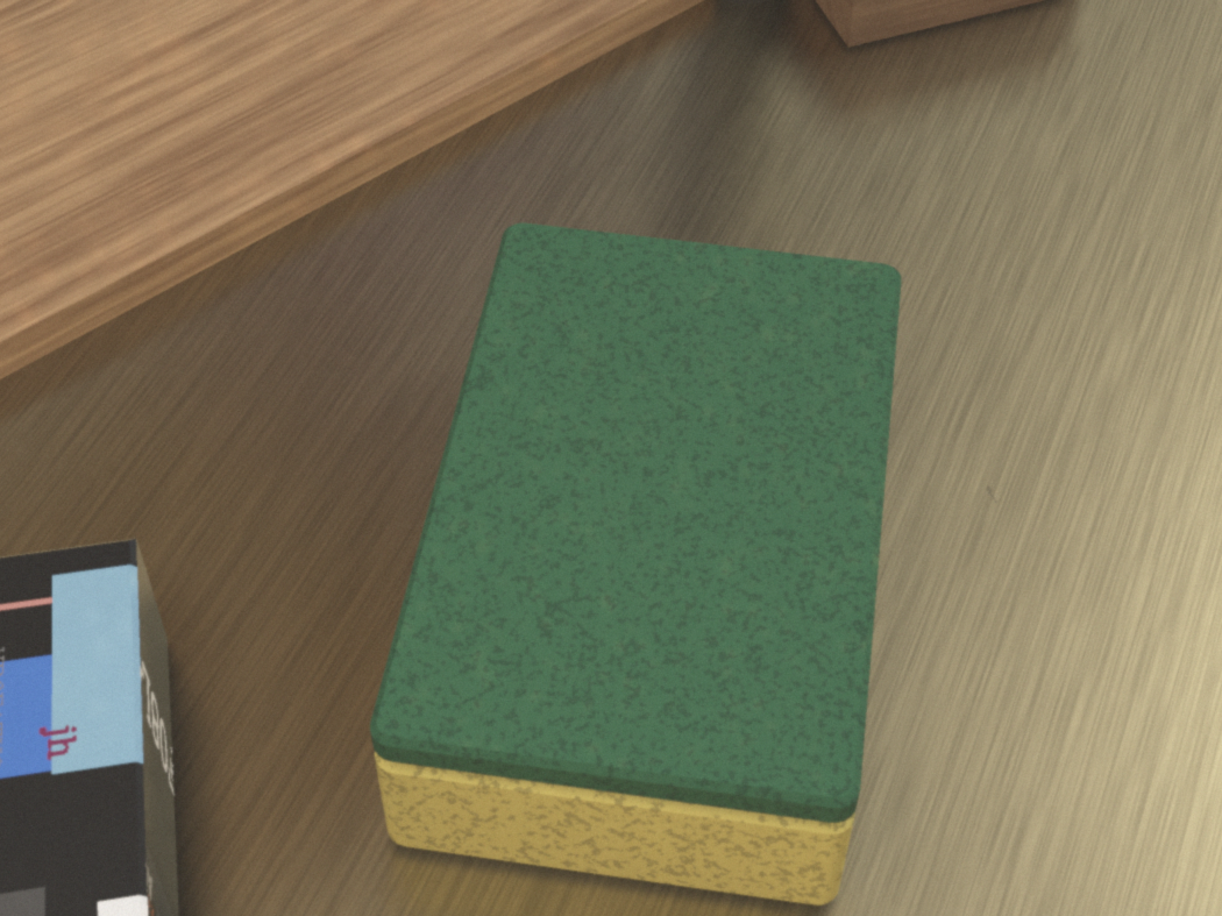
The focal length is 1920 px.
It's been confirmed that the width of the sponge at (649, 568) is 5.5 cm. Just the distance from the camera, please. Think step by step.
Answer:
Physical size ≈ 5.5 cm (from the question)
Opposite edges: (425, 523), (875, 587)
Size in the image = √((875 - 425)² + (587 - 523)²) = 455 px
Distance = focal length × physical size / size in the image = 1920 × 5.5 / 455 = 23.2 cm
